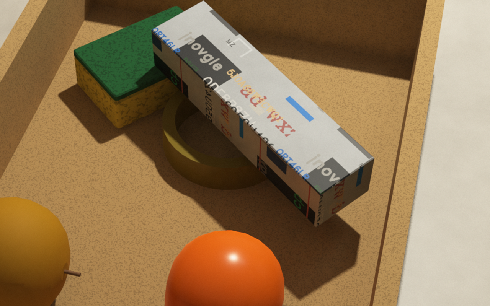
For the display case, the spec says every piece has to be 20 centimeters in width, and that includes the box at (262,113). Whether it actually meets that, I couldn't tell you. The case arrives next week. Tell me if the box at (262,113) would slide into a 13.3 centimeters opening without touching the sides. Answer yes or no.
Yes
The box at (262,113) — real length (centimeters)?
18.8 centimeters.
